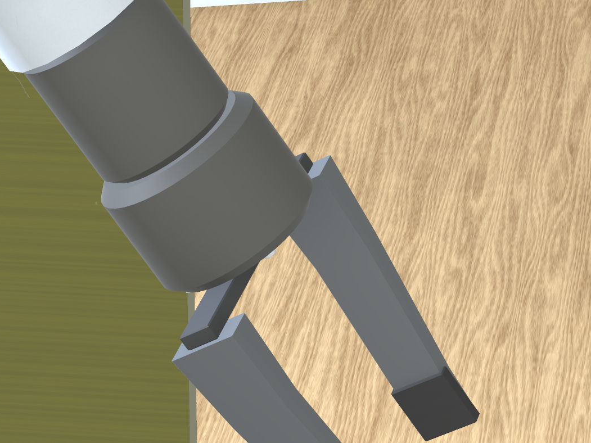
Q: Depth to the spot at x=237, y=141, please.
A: 1121 millimeters
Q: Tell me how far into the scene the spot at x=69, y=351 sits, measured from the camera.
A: 1554 millimeters
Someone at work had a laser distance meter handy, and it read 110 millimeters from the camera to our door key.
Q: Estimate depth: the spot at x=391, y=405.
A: 3346 millimeters
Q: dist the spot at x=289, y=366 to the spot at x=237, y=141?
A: 2319 millimeters
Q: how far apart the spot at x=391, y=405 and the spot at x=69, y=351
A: 1807 millimeters
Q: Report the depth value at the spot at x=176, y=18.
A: 1129 millimeters
